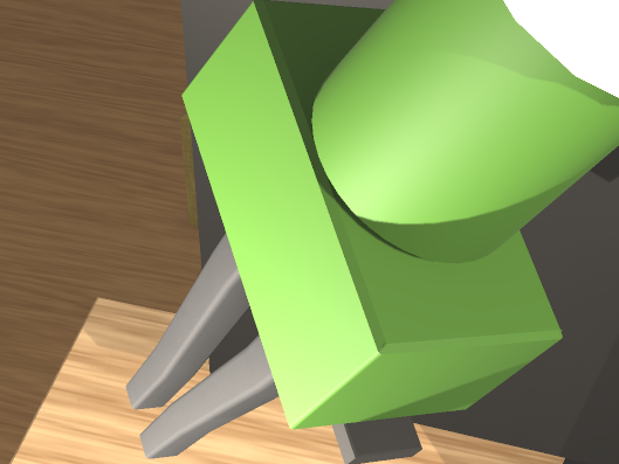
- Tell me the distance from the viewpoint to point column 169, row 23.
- 98.9 inches.
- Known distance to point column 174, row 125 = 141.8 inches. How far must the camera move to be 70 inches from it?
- 71.8 inches.
